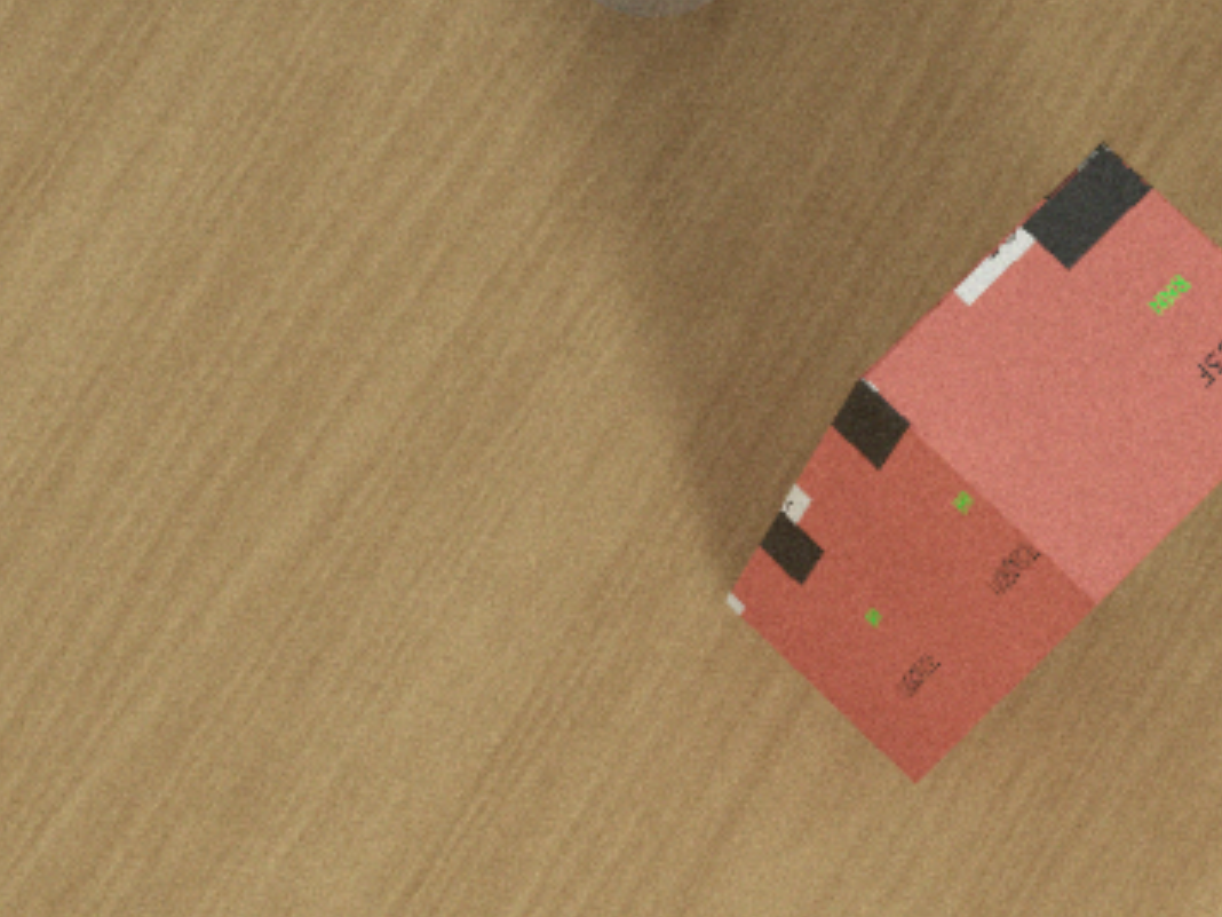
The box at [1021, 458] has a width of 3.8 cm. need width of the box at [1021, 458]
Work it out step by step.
Physical size = 3.8 cm (as stated)
Answer: 3.8 cm
